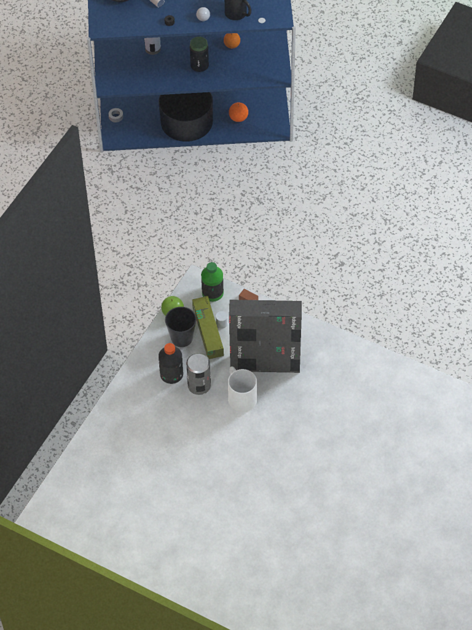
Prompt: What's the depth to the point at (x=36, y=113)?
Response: 6.46 metres.

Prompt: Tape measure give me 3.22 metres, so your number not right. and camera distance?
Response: 3.22 metres.

